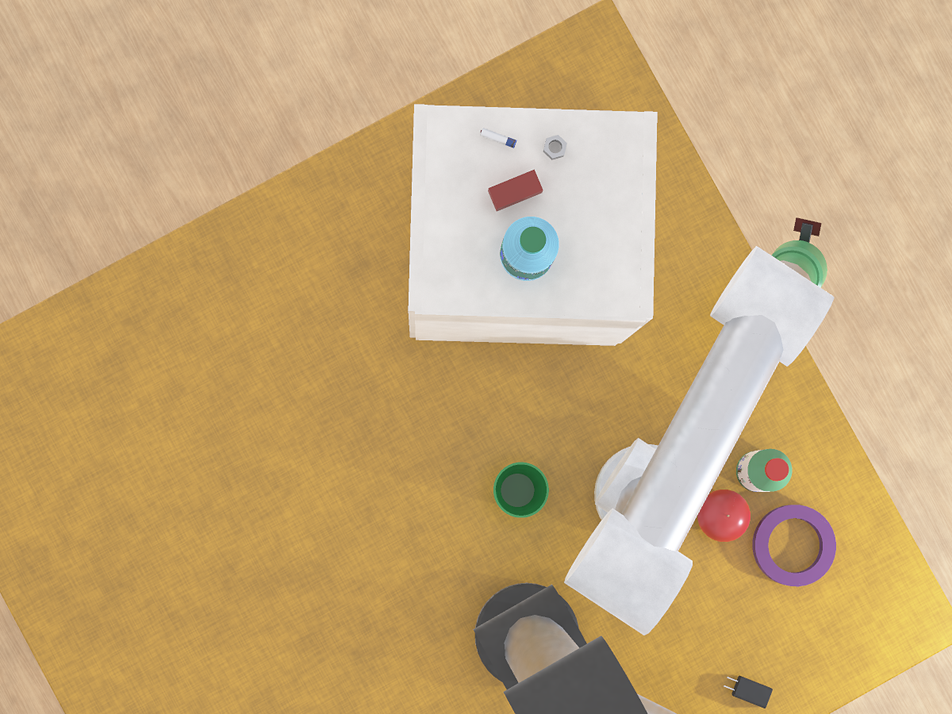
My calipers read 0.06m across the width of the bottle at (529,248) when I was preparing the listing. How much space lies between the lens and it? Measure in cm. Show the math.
Real span = 6.0 cm (as stated)
Endpoints: (504, 236), (553, 260)
Span in the image = √((553 - 504)² + (260 - 236)²) = 55 px
Focal length ≈ 2070 px
Distance = focal length × real span / span in the image = 2070 × 6.0 / 55 = 225.8 cm
